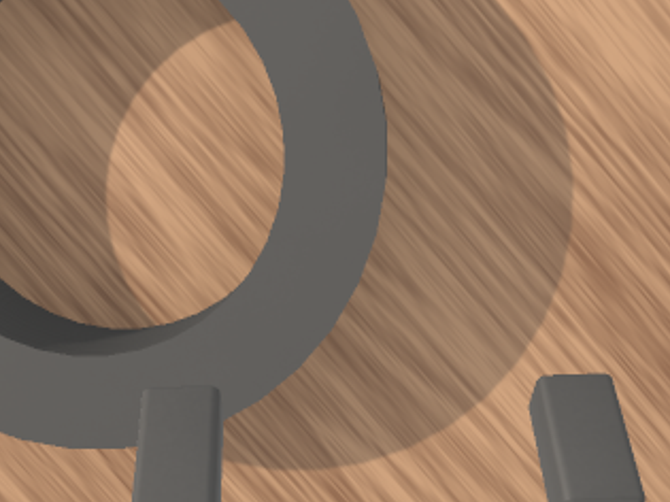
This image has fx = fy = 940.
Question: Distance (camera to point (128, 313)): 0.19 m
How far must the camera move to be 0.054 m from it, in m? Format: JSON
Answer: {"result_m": 0.136}

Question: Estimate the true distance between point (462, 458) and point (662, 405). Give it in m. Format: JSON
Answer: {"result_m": 0.041}

